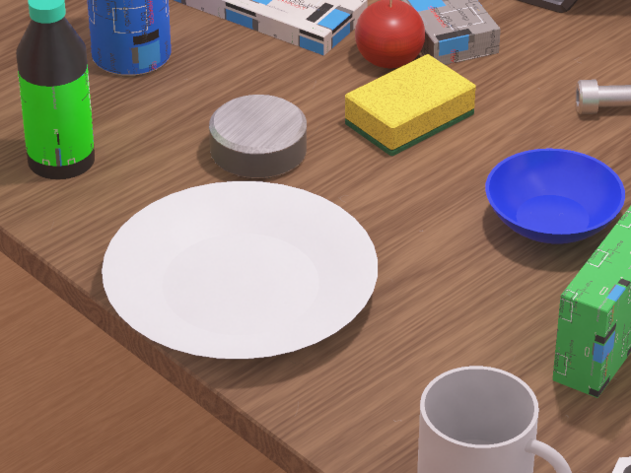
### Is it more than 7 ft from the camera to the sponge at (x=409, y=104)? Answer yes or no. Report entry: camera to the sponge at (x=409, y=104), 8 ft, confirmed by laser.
Yes

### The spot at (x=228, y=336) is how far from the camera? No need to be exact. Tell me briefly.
7 ft from the camera.

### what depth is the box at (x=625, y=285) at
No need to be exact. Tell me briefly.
7 ft from the camera.

